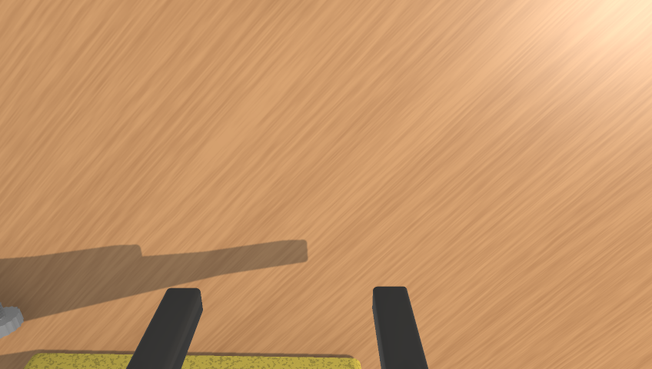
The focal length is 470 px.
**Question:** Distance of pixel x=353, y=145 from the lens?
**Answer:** 13.4 cm or so.

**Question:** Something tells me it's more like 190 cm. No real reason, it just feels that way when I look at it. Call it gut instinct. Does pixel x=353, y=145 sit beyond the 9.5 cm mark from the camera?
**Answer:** Yes.

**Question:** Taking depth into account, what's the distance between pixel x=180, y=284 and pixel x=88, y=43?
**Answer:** Roughly 7.4 cm.

